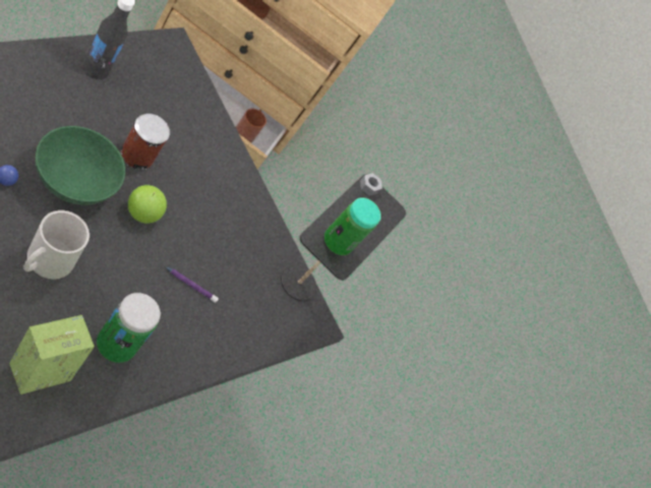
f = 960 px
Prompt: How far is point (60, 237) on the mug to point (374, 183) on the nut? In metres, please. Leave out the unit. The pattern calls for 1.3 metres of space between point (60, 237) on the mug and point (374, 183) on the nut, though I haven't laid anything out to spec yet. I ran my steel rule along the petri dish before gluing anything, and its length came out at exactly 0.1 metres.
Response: 0.6

